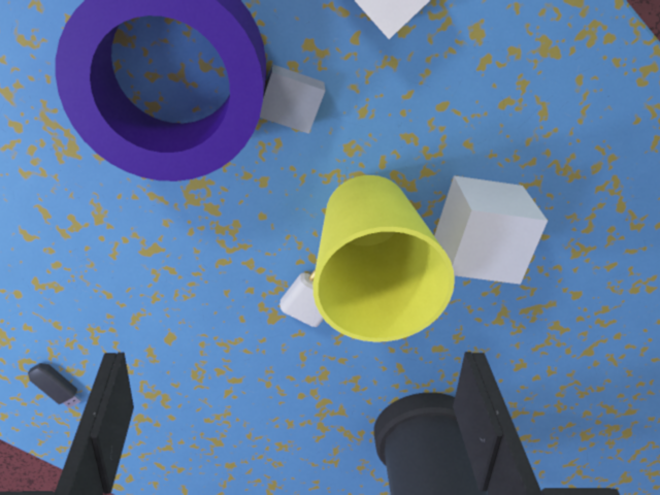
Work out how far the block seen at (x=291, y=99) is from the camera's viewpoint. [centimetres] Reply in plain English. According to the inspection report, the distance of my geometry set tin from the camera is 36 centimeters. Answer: About 37 centimeters from the camera.
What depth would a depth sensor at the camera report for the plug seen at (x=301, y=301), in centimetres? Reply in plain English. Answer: About 45 centimeters.
